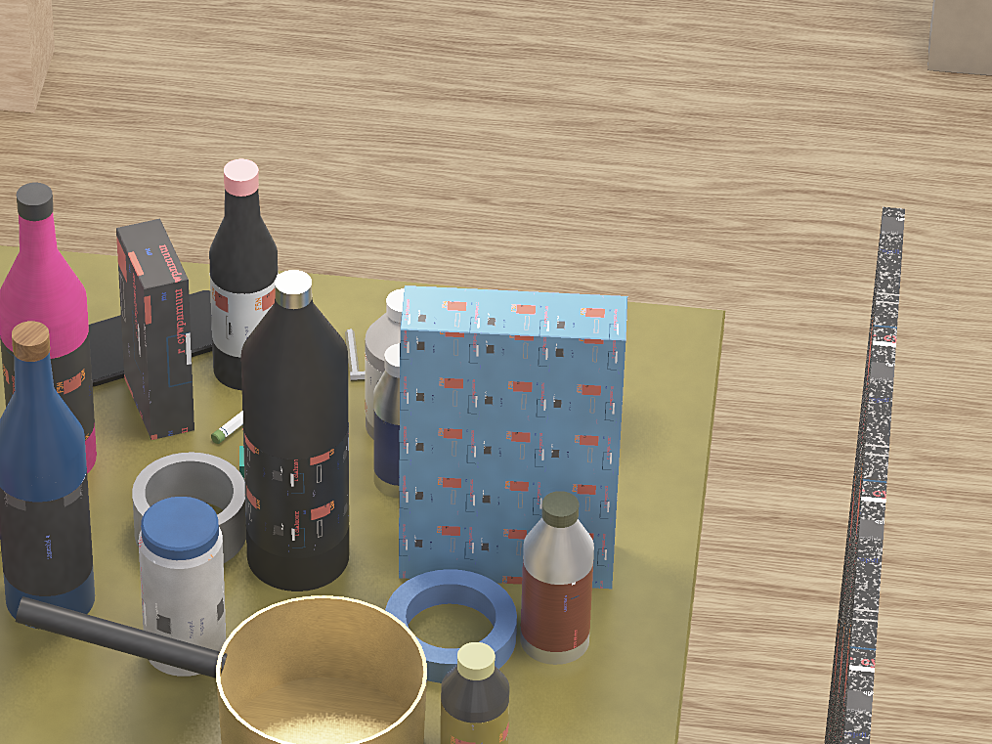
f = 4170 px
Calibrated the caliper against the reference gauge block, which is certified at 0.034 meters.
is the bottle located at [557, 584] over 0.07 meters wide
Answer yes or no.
No.
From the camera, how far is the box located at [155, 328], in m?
3.6 meters.
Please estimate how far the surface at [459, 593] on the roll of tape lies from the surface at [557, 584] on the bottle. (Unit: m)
0.13 meters.
